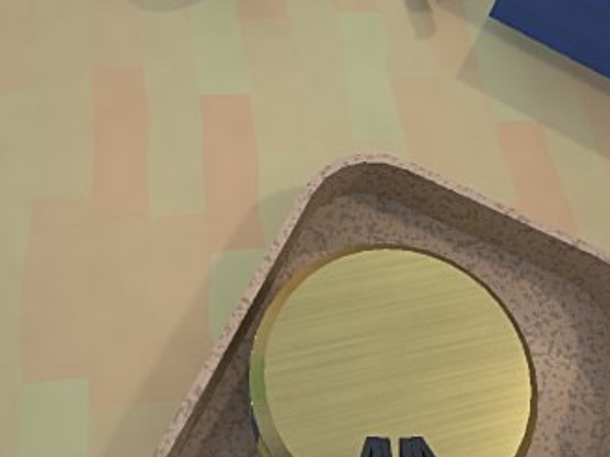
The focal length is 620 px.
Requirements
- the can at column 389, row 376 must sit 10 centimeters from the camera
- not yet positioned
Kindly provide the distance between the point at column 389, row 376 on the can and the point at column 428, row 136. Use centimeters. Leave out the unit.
12.2
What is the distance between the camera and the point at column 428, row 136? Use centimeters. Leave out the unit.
25.8
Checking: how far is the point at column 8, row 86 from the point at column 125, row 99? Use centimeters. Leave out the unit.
4.5
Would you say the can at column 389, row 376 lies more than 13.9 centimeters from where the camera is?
Yes
